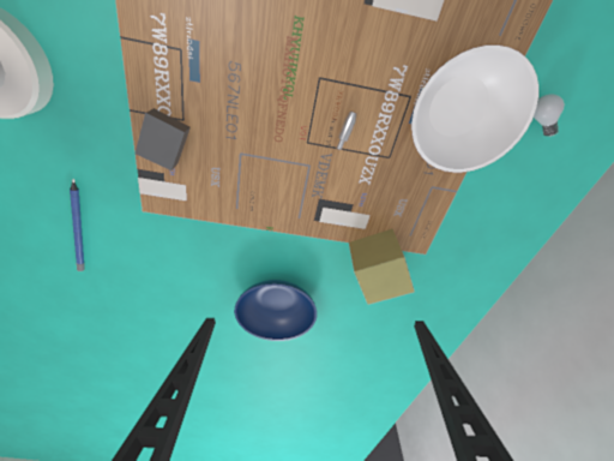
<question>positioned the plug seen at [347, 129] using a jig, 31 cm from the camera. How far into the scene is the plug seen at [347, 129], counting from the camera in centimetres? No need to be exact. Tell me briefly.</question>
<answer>31 cm from the camera.</answer>
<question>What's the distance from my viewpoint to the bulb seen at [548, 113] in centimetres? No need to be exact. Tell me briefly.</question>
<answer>Depth: 29 cm.</answer>
